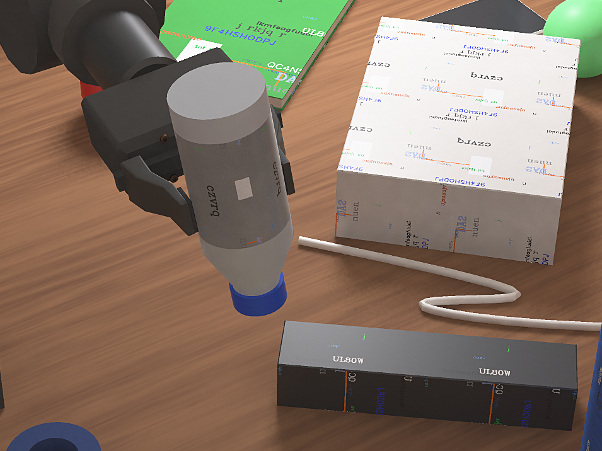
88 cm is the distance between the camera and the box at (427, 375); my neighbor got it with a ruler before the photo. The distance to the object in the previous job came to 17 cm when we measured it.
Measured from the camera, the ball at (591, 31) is 110.6 cm away.
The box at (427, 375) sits 88 cm from the camera.
